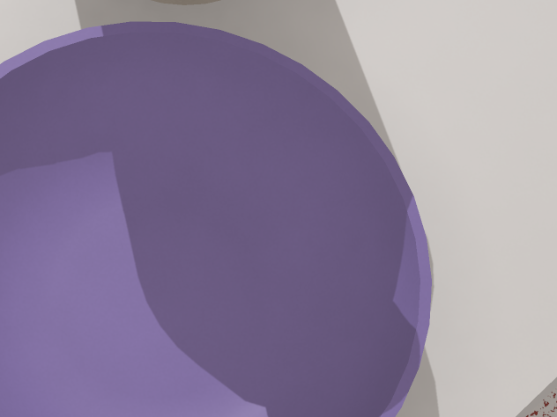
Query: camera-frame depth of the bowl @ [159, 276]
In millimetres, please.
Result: Roughly 416 mm
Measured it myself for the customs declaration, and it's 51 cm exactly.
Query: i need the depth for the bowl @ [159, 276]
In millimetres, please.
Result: 510 mm
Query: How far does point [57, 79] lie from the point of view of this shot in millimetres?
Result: Roughly 504 mm
